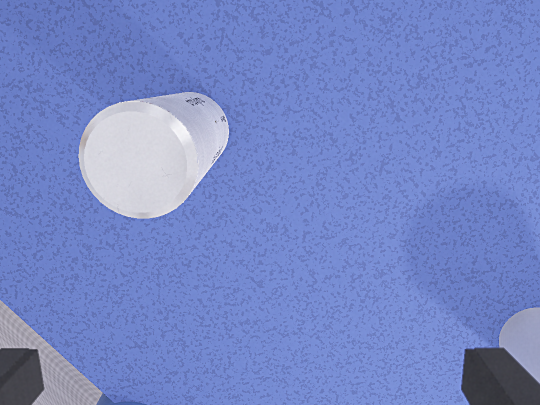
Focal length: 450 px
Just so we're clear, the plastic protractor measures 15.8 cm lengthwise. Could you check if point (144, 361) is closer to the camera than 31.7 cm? Nope
